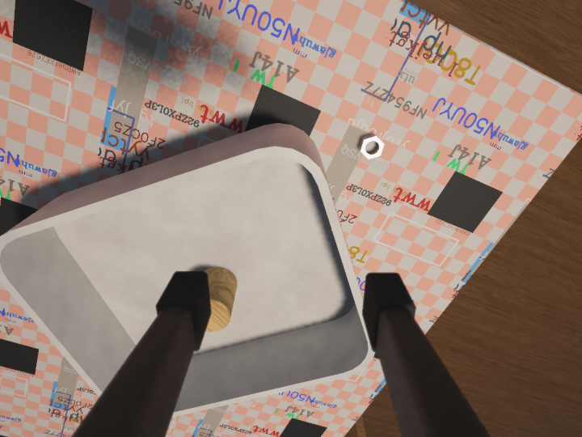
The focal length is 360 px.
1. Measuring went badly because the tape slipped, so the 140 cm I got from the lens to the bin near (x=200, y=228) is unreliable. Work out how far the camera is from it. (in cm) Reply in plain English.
It's about 37.3 cm away.
